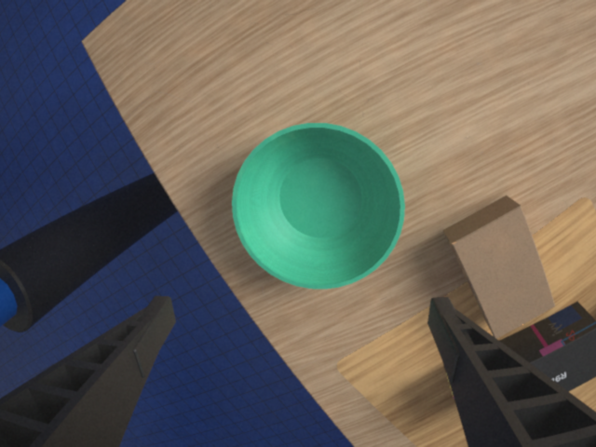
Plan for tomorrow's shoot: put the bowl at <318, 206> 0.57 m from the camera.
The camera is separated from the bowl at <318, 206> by 0.27 m.
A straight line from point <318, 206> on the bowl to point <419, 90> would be 0.11 m long.
